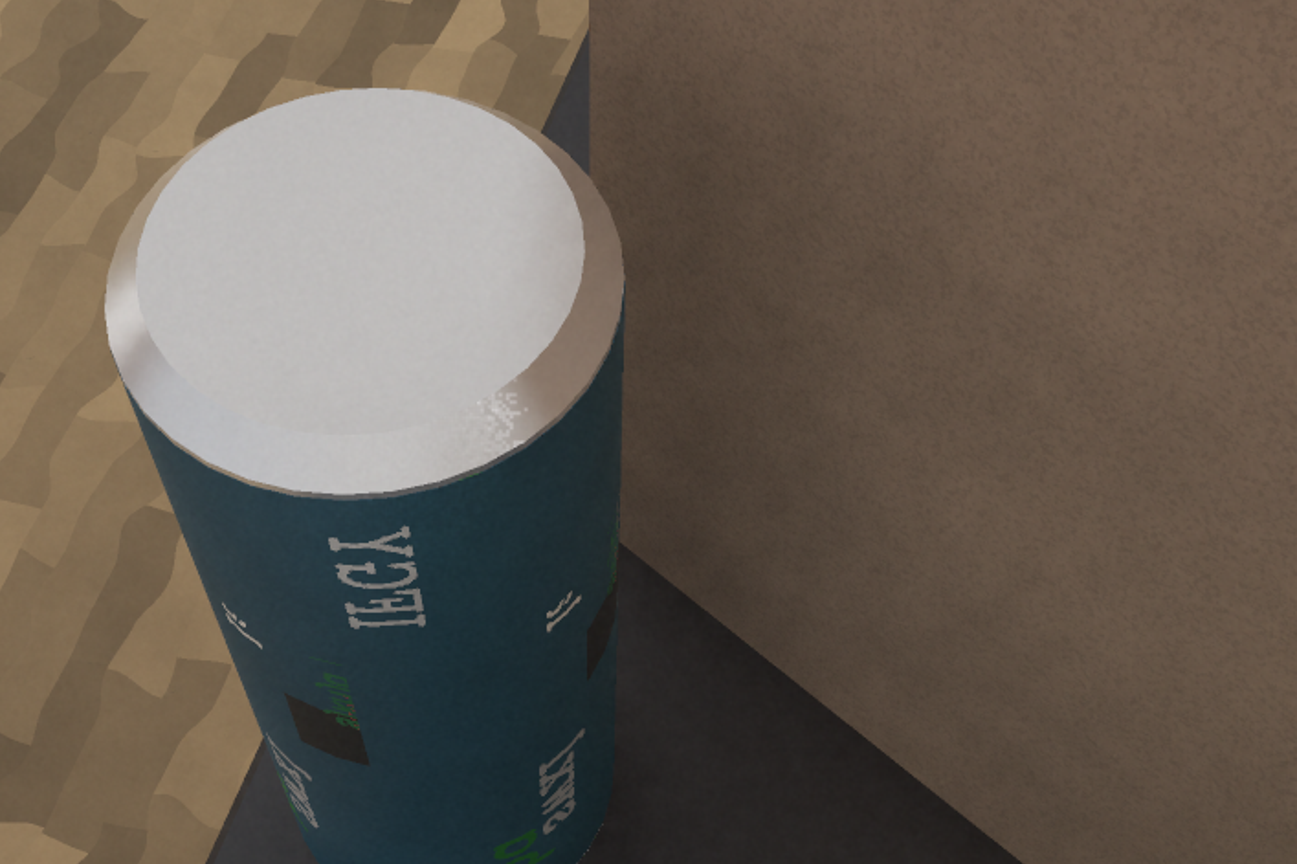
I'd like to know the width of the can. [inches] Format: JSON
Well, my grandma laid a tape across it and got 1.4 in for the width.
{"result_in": 1.4}

